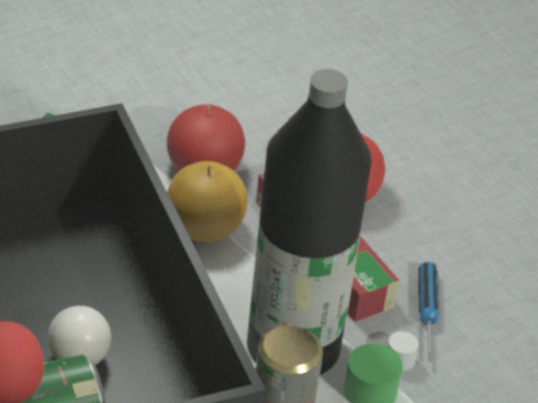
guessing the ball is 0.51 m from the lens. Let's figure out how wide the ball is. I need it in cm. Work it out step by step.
Depth ≈ 146.6 cm
Edge pixels: (48, 330), (111, 337)
Apparent size = √((111 - 48)² + (337 - 330)²) = 63 px
Focal length ≈ 1650 px
Real size = depth · apparent size / focal length = 146.6 · 63 / 1650 = 5.6 cm
